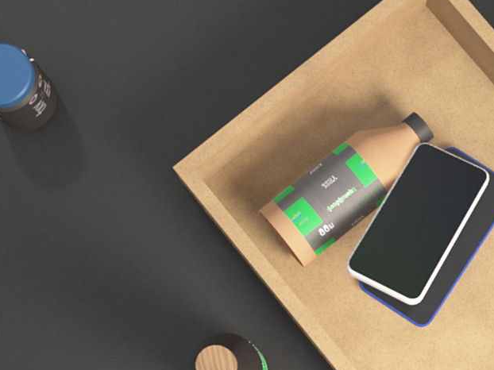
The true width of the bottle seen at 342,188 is 6.4 cm.
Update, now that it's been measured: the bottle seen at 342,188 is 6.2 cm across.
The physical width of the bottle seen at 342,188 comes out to 6.2 cm.
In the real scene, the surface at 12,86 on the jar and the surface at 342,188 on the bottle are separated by 29.4 cm, point to point.
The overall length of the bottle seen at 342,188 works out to 16.5 cm.
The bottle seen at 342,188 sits 110 cm from the camera.
